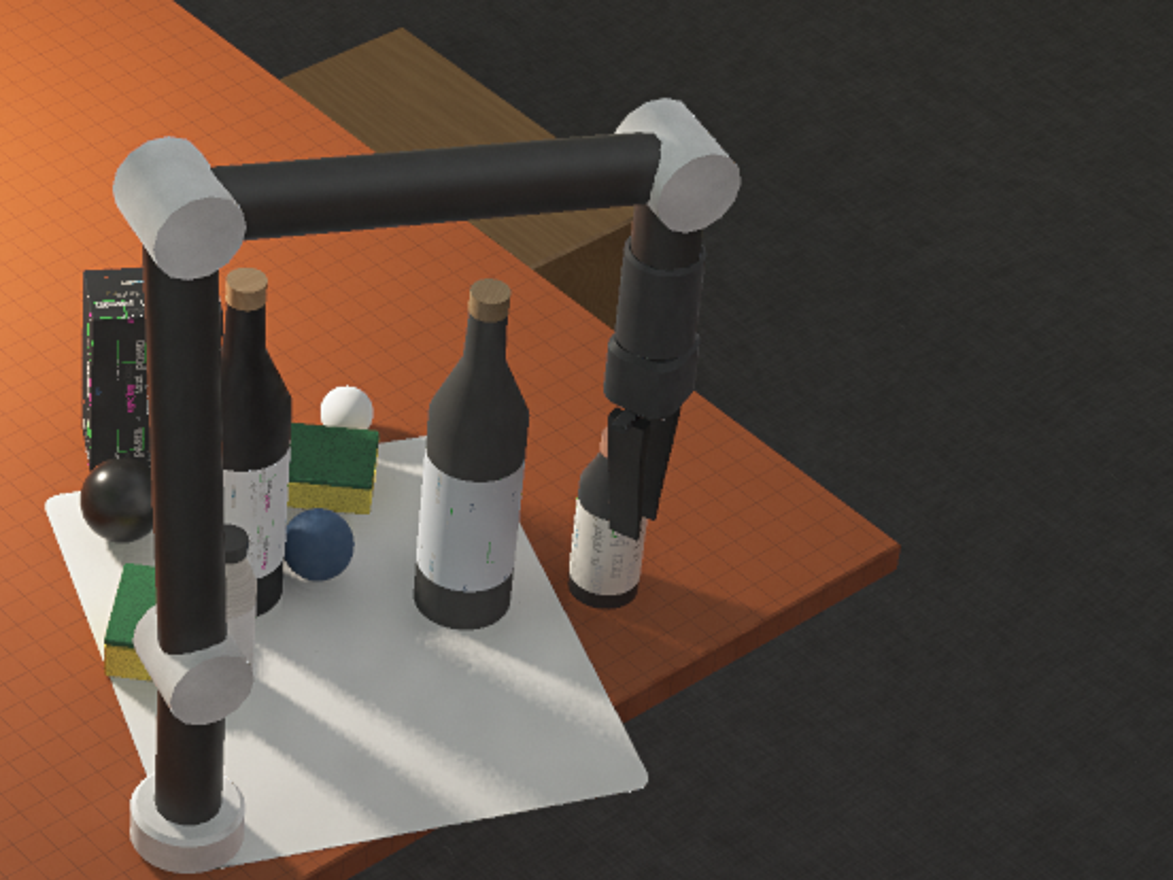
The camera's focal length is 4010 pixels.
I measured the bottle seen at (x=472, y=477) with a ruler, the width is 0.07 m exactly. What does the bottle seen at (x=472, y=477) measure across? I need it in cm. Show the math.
Actual size = 7.0 cm (your figure)
So the width is 7.0 cm.
